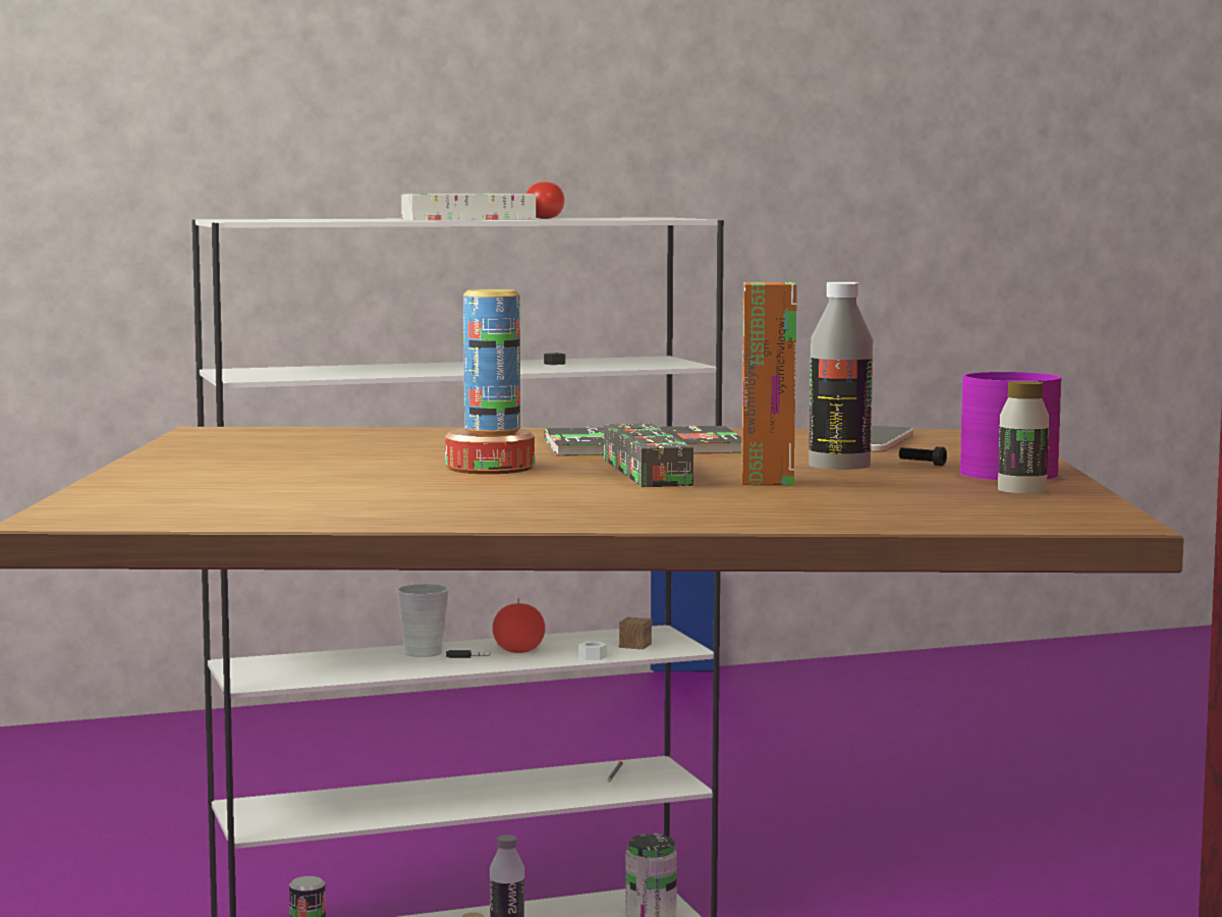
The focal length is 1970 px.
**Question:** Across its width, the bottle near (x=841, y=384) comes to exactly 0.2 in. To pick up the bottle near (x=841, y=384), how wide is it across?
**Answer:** I think there's been a mix-up: it looks like 0.2 ft, not 0.2 in.

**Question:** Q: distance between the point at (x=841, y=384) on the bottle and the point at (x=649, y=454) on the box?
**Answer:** 0.7 ft.

